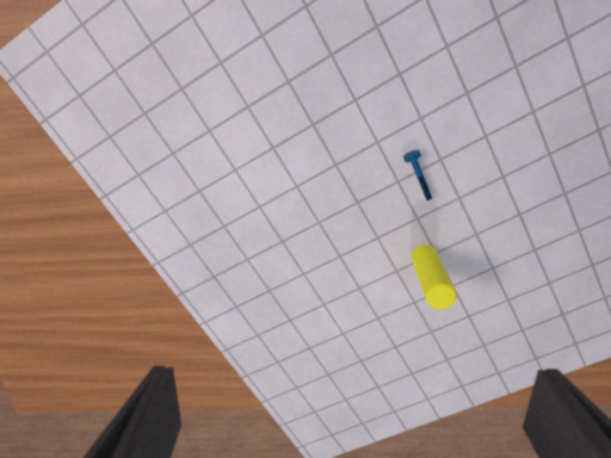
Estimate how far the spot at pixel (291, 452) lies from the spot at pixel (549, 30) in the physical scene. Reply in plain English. approx 1488 mm
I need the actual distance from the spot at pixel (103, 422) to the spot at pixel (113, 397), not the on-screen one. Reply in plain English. Roughly 1244 mm in a straight line.
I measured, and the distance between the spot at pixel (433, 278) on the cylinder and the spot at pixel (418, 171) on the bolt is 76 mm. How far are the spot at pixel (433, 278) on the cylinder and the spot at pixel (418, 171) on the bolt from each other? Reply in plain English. I get 76 mm.
